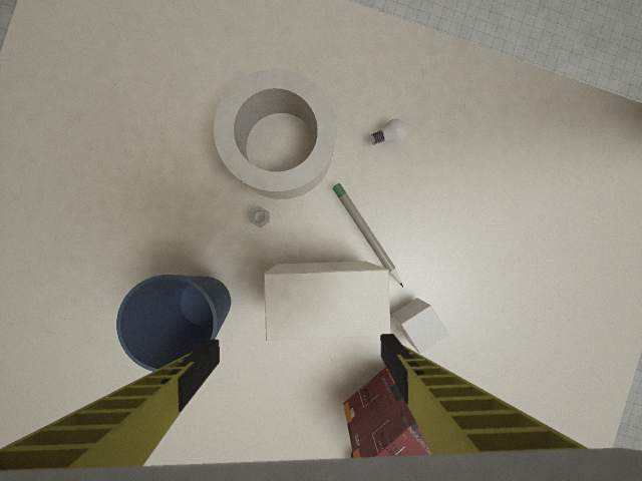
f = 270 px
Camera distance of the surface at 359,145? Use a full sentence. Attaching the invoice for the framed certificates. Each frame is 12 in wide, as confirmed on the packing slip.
The depth of the surface at 359,145 is 11.7 in.
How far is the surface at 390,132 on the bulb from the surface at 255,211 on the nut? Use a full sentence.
Measured in 3D, the distance from the surface at 390,132 on the bulb to the surface at 255,211 on the nut is 6.4 in.
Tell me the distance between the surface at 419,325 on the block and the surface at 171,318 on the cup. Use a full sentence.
The vector from the surface at 419,325 on the block to the surface at 171,318 on the cup has a length of 9.6 in.
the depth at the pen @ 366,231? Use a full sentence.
The camera is separated from the pen @ 366,231 by 11.3 in.
